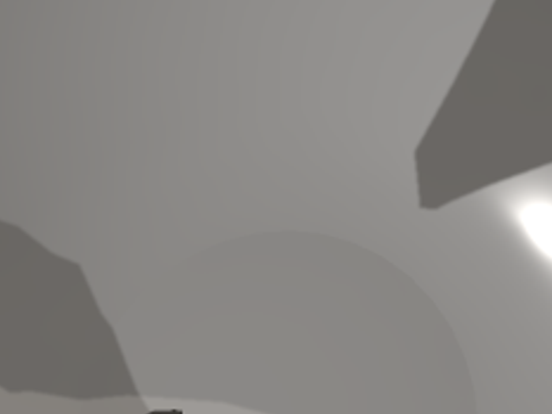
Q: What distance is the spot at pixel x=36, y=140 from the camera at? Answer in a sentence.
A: The camera sees the spot at pixel x=36, y=140 at a depth of 0.138 meters.
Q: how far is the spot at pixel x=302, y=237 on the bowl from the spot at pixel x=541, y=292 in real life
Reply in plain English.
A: Straight-line distance, the spot at pixel x=302, y=237 on the bowl to the spot at pixel x=541, y=292: 0.053 meters.
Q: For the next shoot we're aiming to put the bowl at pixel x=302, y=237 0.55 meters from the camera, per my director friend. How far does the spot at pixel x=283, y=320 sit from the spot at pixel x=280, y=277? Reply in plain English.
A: Straight-line distance, the spot at pixel x=280, y=277 to the spot at pixel x=283, y=320: 0.009 meters.
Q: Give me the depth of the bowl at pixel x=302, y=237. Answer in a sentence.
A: The z-distance from the camera to the bowl at pixel x=302, y=237 is 0.154 meters.
